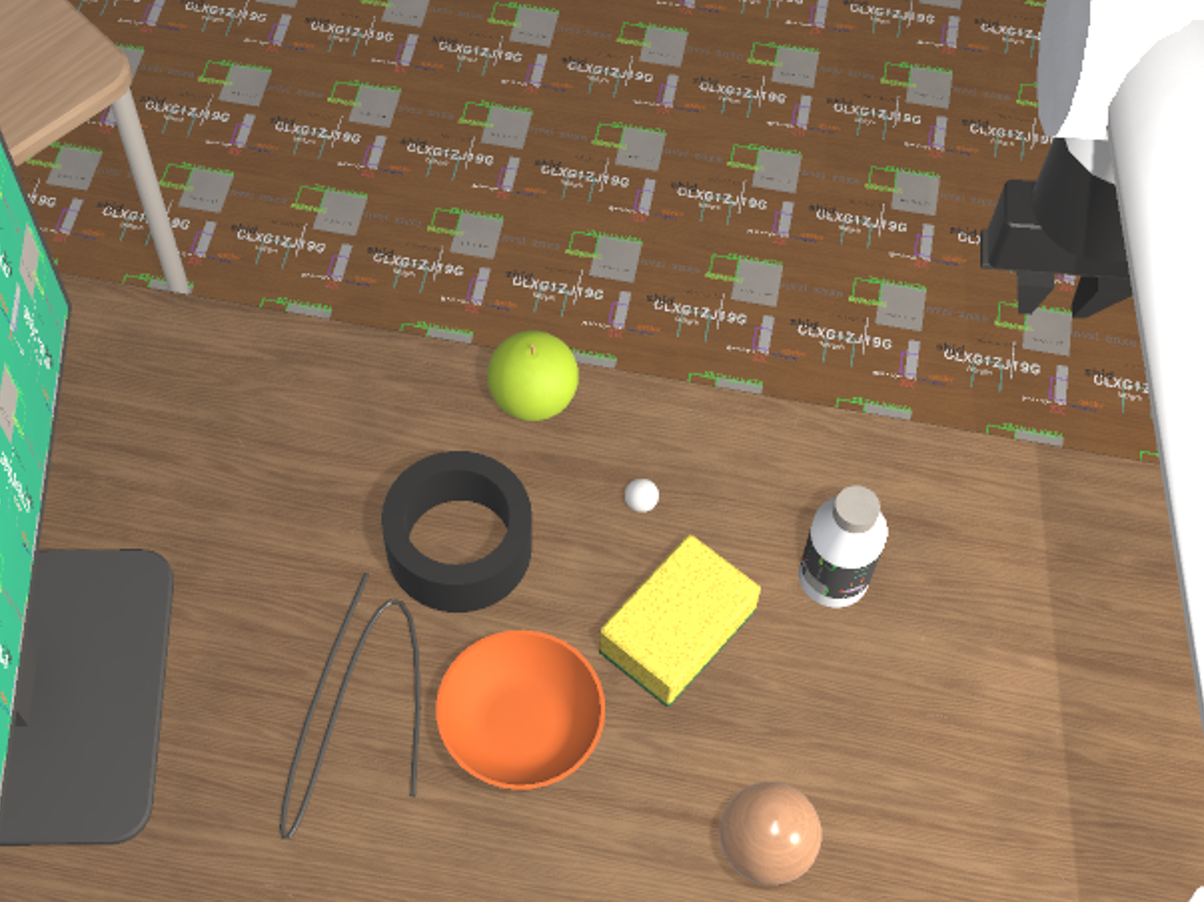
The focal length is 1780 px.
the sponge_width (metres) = 0.07
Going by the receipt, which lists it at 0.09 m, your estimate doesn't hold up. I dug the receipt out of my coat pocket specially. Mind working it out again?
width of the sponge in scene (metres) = 0.09
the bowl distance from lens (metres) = 1.61
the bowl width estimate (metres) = 0.15
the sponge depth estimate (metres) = 1.6
